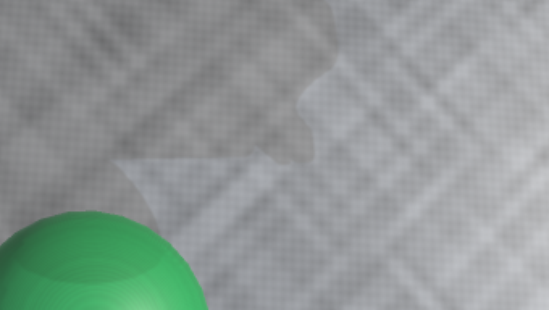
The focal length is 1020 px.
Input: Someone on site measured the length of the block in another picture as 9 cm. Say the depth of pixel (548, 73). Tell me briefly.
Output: It's 21.4 cm away.
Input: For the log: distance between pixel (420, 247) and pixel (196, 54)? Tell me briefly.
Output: approx 5.6 cm
